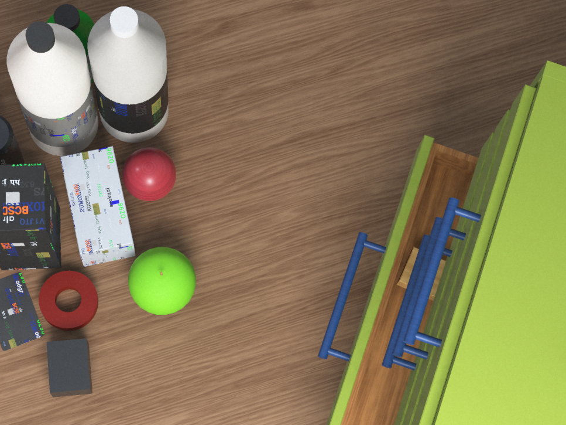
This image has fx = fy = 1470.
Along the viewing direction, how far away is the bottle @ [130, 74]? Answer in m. Approximately 1.63 metres.
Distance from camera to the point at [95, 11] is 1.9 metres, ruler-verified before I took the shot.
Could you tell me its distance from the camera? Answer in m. 1.9 metres.
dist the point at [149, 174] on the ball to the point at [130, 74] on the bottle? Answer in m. Approximately 0.19 metres.
